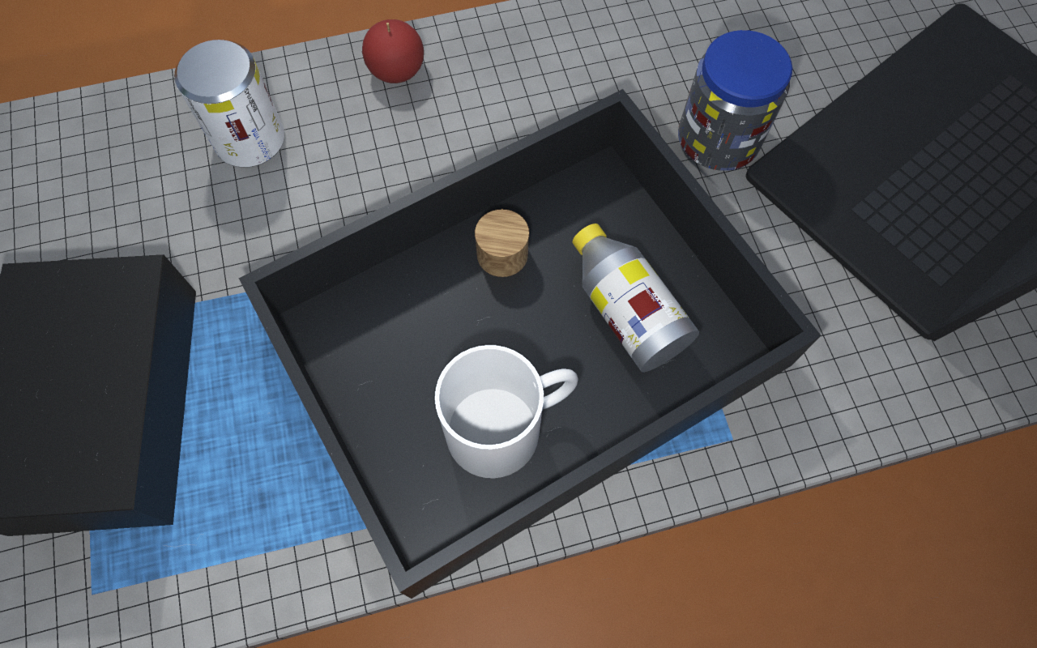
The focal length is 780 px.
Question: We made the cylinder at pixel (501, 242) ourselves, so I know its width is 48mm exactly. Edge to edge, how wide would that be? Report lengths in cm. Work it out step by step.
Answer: Physical size = 4.8 cm (from the question)
There's nothing to calculate: the width is 4.8 cm.
